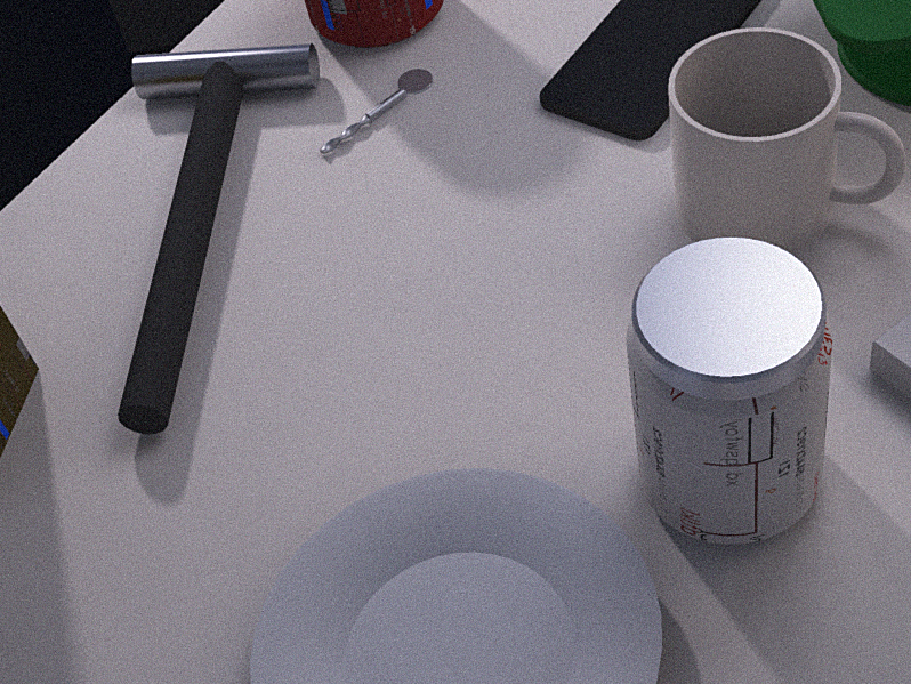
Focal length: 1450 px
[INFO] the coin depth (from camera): 88.9 cm
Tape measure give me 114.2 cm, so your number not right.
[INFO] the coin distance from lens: 114.2 cm
